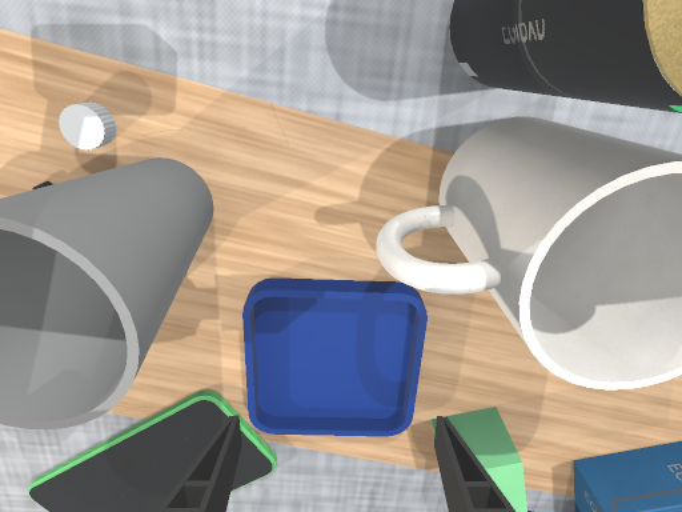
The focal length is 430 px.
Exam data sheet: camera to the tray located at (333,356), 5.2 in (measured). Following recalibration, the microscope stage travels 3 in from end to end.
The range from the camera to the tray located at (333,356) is 5.2 in.
